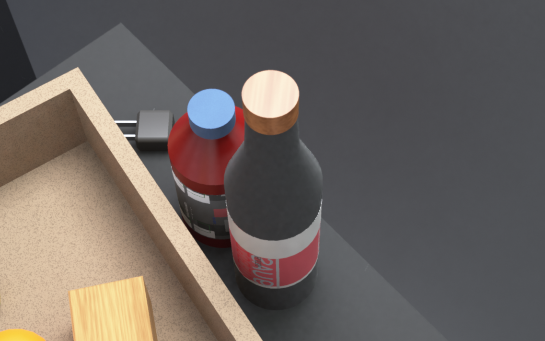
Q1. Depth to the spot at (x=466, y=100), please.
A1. 168.4 cm

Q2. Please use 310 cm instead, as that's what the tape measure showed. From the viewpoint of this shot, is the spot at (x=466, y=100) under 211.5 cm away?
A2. no

